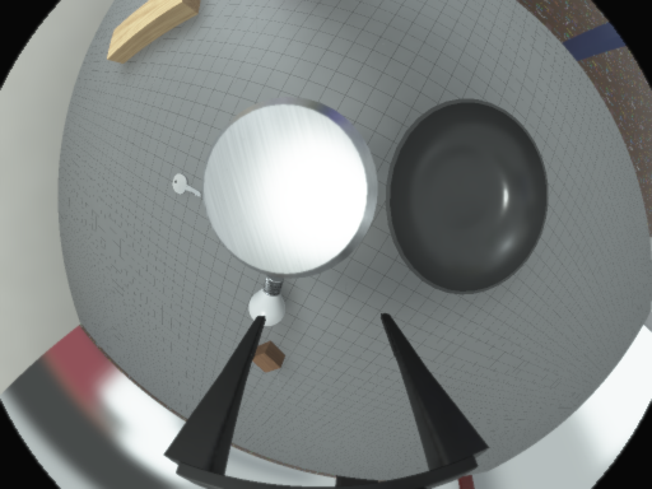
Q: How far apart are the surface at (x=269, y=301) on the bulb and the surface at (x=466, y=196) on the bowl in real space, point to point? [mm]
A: 202
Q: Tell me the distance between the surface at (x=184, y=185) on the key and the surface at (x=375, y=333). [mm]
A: 261
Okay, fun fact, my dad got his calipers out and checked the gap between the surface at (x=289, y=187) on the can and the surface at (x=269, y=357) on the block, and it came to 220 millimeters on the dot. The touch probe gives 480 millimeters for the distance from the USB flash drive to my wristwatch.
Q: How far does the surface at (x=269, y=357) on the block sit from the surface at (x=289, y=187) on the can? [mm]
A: 220
